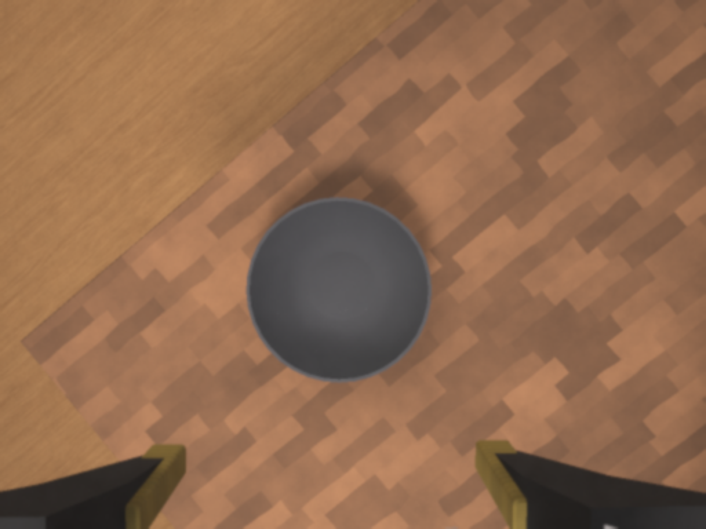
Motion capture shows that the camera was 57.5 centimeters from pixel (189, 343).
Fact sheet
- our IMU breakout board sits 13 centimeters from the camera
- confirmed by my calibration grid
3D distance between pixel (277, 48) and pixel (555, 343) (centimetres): 153.3
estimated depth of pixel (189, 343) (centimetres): 57.5
